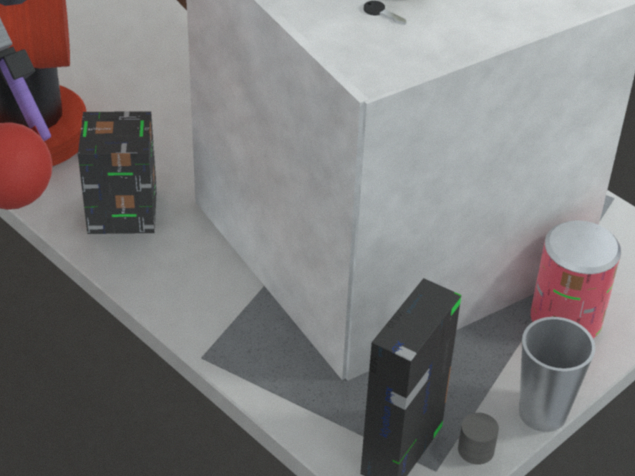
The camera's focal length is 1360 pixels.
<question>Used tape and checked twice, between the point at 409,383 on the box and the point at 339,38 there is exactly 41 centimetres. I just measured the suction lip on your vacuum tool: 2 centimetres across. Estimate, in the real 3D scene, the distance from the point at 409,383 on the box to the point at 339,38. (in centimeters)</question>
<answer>Straight line: 41 centimetres.</answer>
